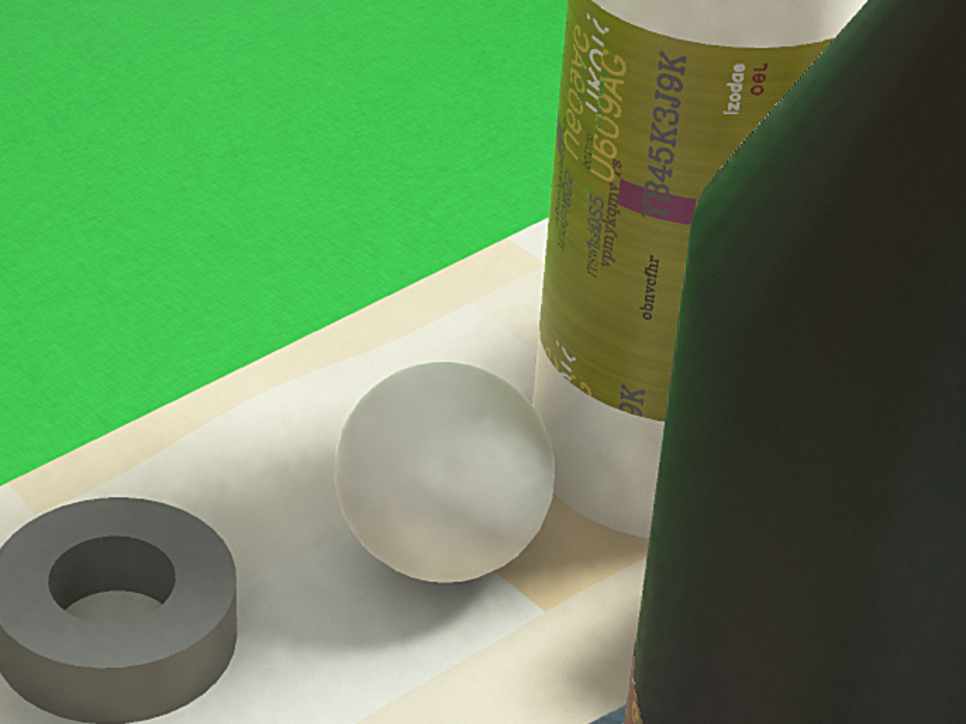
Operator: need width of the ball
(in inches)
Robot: Something like 2.2 inches.
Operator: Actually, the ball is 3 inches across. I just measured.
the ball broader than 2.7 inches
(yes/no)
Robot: Yes.
